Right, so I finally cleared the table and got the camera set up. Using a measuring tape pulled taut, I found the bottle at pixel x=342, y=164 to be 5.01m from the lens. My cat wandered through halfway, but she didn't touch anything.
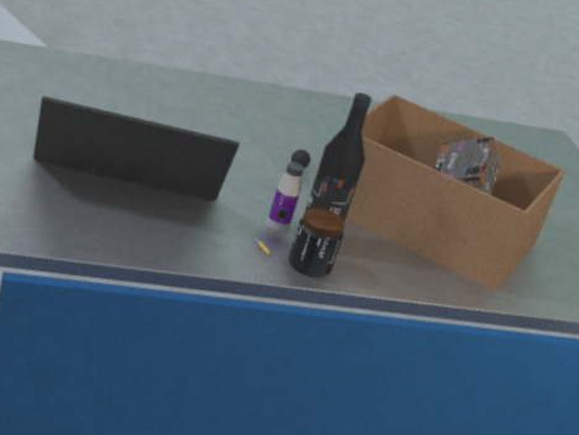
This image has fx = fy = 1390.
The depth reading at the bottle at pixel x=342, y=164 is 5.01m.
